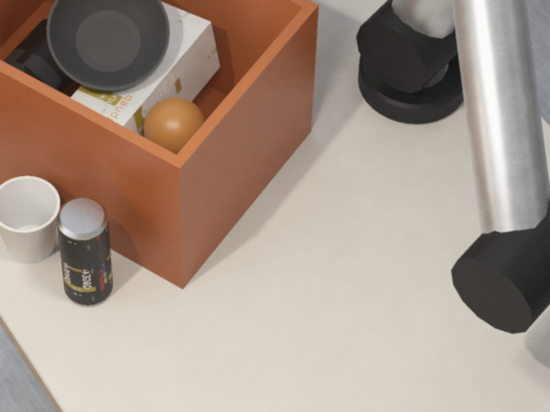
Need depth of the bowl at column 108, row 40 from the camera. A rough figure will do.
It's 7 feet away.

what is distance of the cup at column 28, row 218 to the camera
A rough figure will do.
About 7 feet.

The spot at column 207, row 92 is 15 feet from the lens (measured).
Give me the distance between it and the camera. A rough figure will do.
15 feet, as you mentioned.

